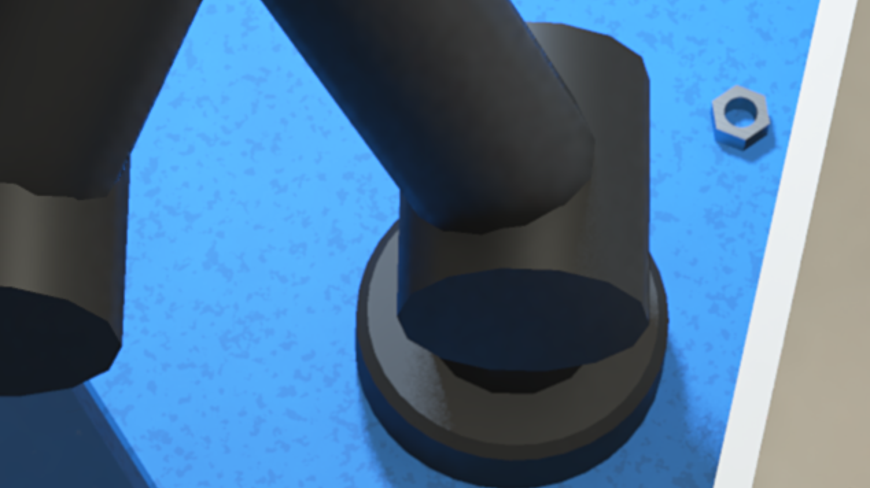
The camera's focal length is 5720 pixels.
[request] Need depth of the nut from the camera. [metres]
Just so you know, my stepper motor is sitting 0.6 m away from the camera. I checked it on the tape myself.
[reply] 2.06 m
